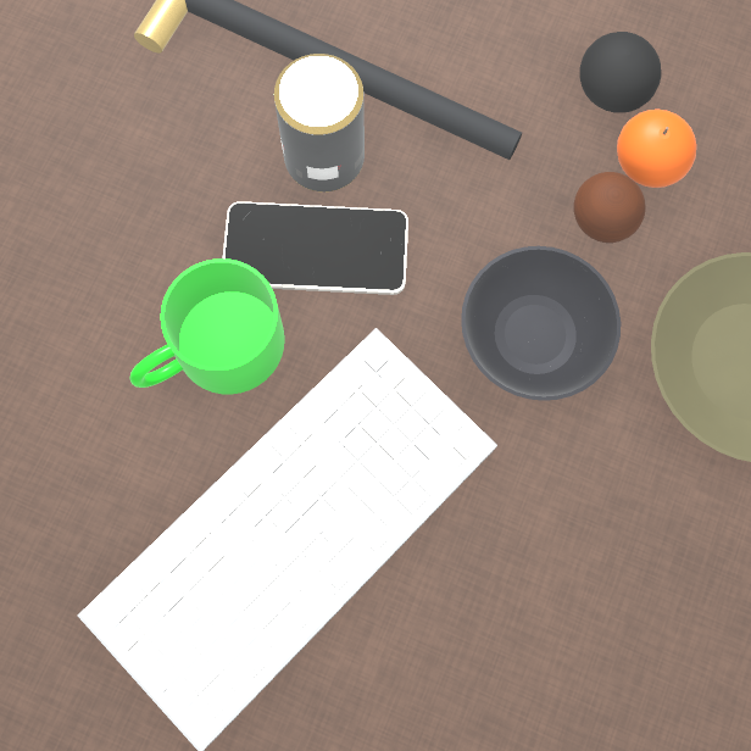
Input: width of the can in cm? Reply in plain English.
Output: Maybe 6.3 centimeters.
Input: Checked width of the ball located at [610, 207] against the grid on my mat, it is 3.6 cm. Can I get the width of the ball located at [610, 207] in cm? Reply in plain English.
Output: 3.6 centimeters wide.
